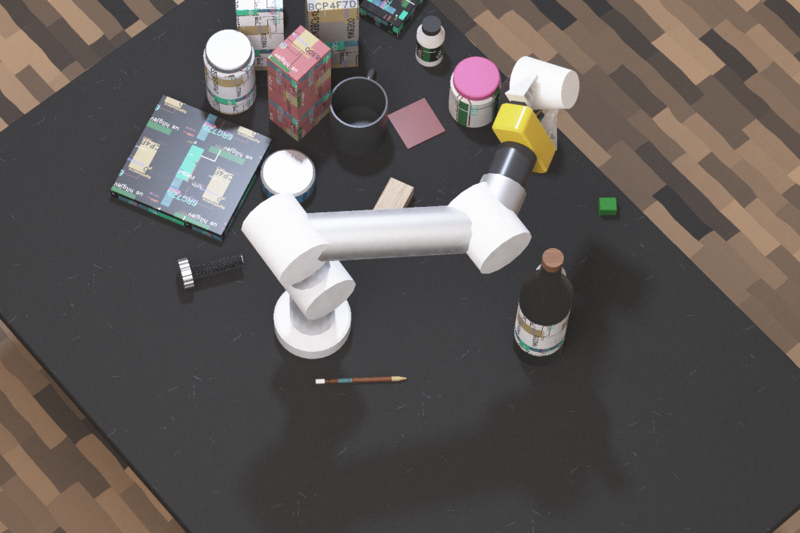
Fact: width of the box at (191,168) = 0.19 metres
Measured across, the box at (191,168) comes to 0.19 metres.
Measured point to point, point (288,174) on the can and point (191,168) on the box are 0.15 metres apart.
